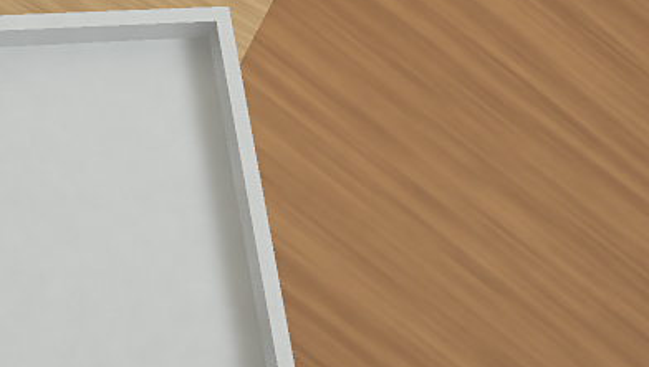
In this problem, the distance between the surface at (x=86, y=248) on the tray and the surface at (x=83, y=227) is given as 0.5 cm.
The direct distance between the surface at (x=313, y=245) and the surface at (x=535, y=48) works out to 8.9 cm.
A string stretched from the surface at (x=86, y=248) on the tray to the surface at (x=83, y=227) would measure 0.5 cm.
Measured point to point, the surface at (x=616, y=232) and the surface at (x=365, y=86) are 7.7 cm apart.
